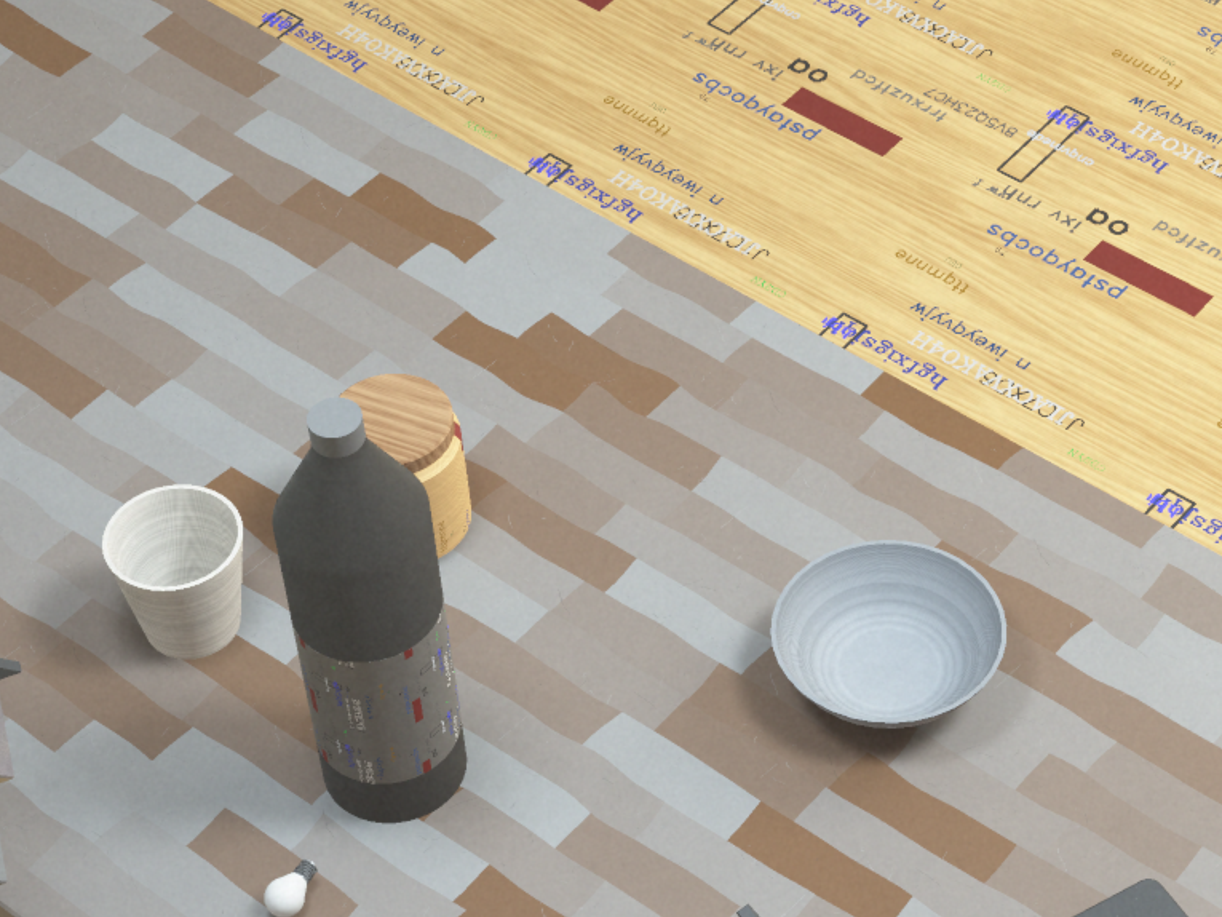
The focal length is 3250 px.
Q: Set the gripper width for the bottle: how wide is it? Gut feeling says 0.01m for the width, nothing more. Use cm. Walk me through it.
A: Distance ≈ 183.6 cm
Edge pixels: (291, 621), (443, 598)
Apparent size = √((443 − 291)² + (621 − 598)²) = 154 px
Real size = distance × apparent size / focal length = 183.6 × 154 / 3250 = 8.7 cm
